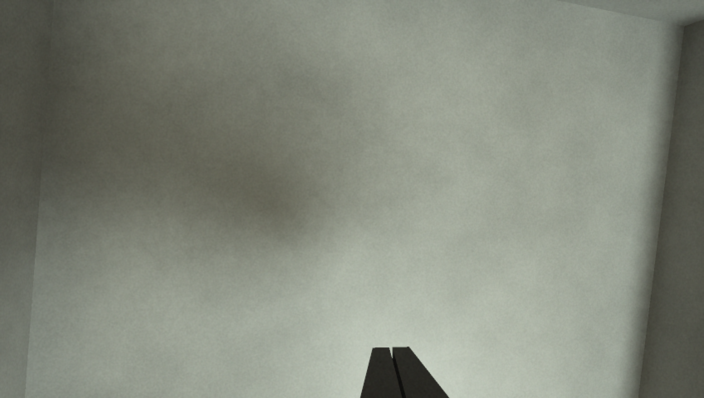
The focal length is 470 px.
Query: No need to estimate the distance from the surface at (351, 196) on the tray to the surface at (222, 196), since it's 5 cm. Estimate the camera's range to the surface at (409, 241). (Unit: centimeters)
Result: 19.5 cm
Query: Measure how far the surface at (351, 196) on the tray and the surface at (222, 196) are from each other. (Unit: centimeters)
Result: 5 cm
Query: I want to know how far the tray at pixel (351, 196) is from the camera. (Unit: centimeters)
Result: 18.9 cm
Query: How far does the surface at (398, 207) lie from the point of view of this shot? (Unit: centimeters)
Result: 19.3 cm
